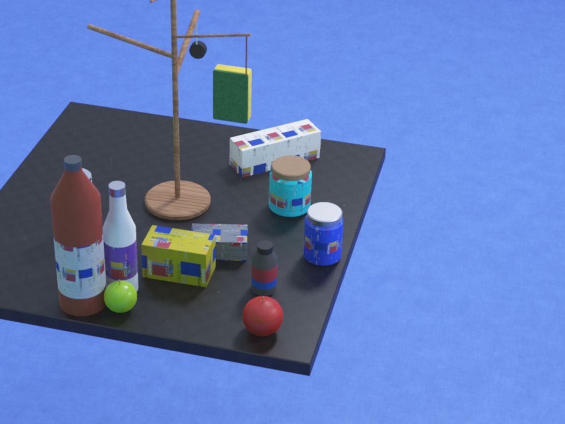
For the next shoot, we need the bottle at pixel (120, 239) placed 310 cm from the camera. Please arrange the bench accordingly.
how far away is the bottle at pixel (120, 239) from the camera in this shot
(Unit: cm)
That's 232cm.
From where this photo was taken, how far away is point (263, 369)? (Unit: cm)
346cm.
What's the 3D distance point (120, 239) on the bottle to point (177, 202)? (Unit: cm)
Roughly 34cm in a straight line.
